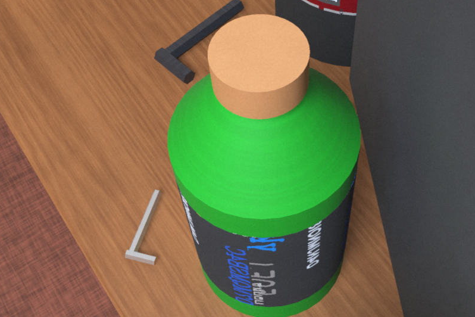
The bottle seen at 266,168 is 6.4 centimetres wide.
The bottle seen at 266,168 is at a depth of 20.8 centimetres.
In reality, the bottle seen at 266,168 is 6.4 centimetres wide.
